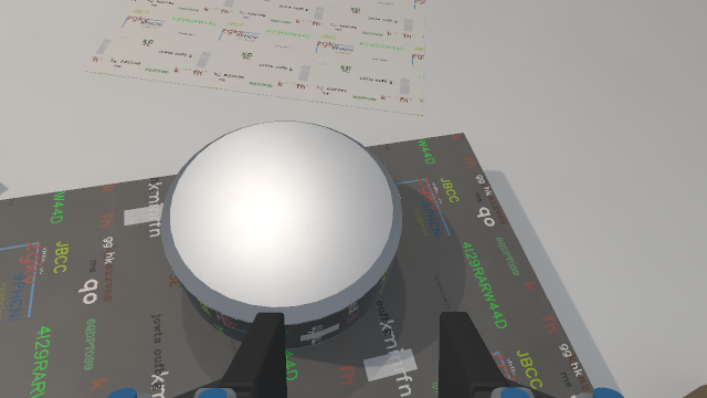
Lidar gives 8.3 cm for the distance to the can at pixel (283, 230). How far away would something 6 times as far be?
49.8 cm.
